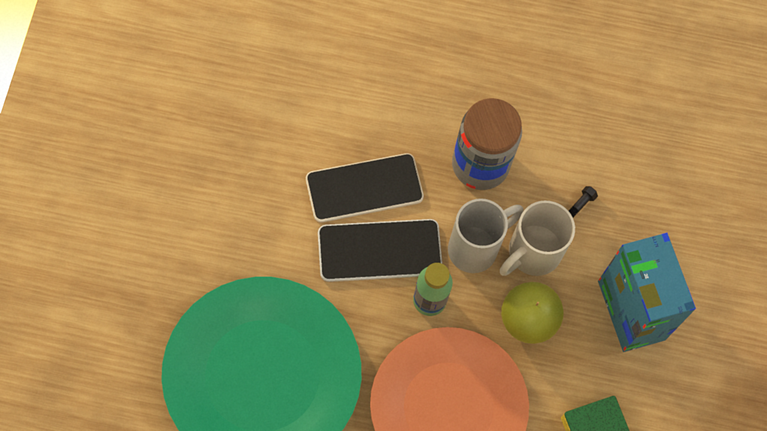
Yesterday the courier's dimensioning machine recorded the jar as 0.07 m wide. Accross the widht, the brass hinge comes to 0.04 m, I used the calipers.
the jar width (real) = 0.07 m
